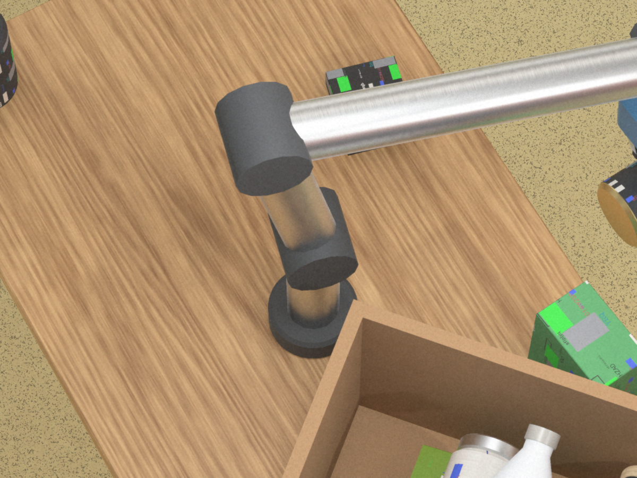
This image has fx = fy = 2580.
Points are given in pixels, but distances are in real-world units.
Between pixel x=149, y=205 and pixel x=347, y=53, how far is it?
0.27 m
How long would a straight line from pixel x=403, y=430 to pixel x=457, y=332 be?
0.12 m
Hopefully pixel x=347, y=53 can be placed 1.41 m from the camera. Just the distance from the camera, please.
2.71 m
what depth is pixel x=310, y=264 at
2.37 m
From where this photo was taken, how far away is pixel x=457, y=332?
2.57 m
